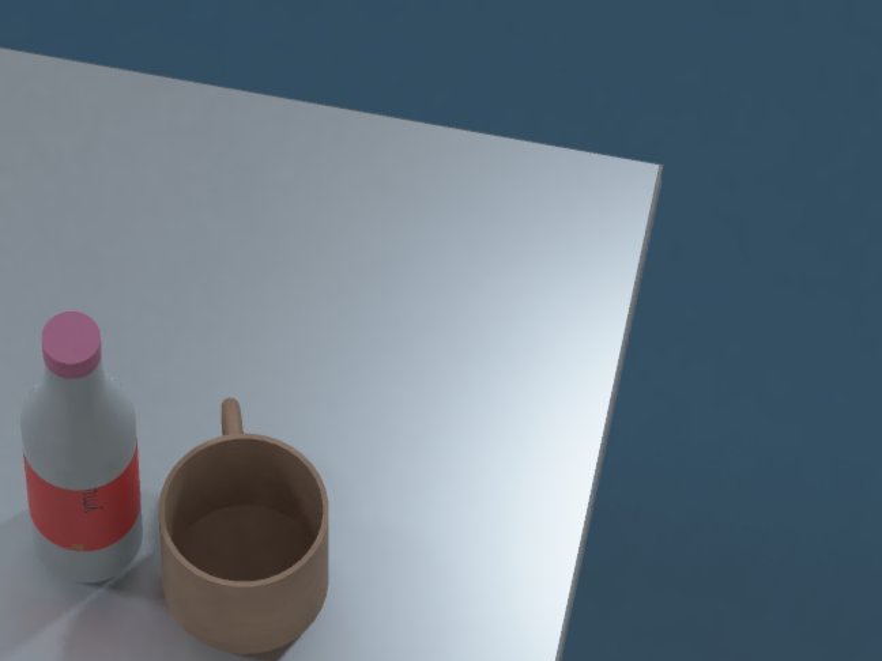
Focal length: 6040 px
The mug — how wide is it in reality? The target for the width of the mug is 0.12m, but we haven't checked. 0.09m
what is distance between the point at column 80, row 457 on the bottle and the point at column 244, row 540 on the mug 0.17m
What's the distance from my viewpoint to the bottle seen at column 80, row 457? 3.11m
